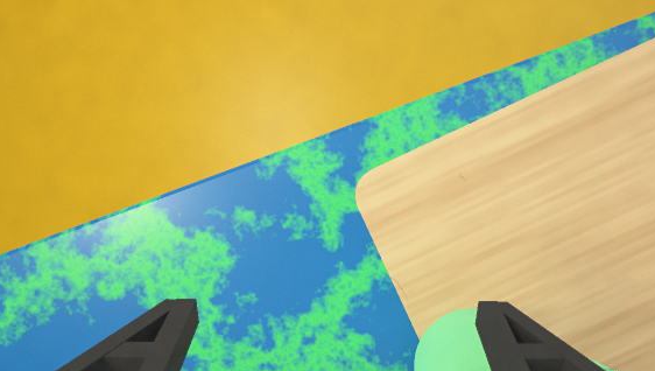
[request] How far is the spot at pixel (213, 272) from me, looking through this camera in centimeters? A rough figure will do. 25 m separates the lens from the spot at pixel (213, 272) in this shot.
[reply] Roughly 25 cm. The 25 m figure must have the wrong number or unit.
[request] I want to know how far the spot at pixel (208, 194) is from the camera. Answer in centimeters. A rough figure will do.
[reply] Its depth is about 25 cm.
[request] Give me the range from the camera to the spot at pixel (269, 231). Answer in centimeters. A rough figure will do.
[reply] The spot at pixel (269, 231) sits about 24 cm away.
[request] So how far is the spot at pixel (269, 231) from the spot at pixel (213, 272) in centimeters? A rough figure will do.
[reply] 3 cm or so.
